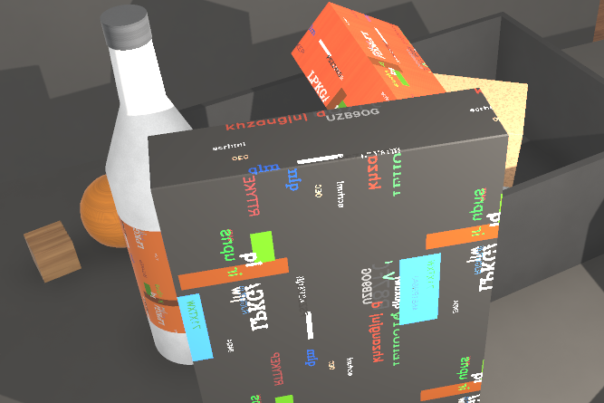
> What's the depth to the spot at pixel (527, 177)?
884mm
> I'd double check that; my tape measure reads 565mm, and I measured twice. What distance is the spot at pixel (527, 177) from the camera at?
565mm
